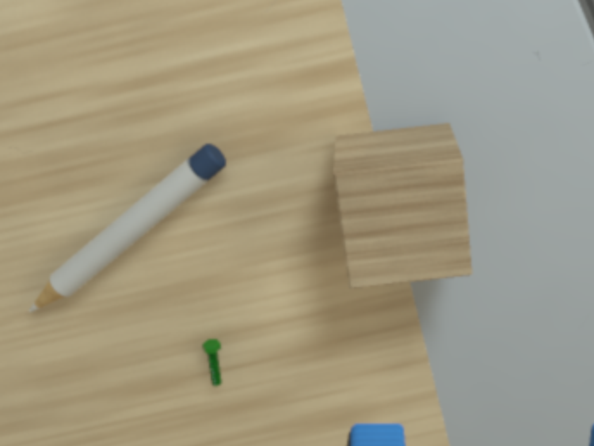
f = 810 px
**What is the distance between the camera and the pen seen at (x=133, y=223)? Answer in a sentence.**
The camera is separated from the pen seen at (x=133, y=223) by 29 centimeters.

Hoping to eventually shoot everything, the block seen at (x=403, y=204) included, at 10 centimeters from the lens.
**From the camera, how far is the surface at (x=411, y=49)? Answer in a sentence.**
The camera sees the surface at (x=411, y=49) at a depth of 27.1 centimeters.

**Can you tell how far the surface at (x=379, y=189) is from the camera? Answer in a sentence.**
Seen from the camera, the surface at (x=379, y=189) lies at a depth of 24.7 centimeters.

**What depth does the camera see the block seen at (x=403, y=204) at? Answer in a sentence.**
In camera coordinates, the block seen at (x=403, y=204) has a depth of 24.9 centimeters.

